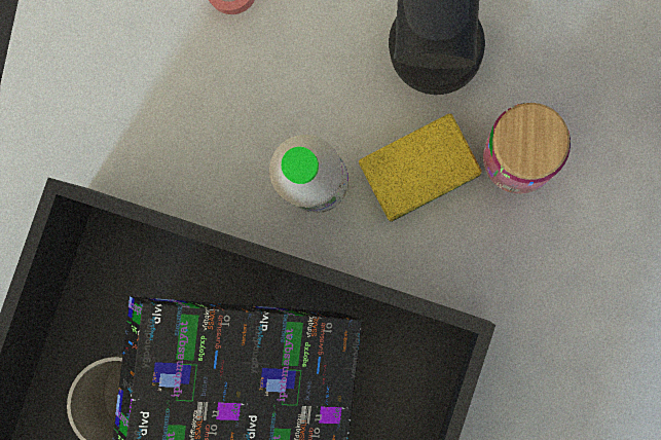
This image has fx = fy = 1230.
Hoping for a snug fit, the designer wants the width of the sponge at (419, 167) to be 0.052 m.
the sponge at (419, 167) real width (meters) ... 0.064
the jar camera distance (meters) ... 1.021
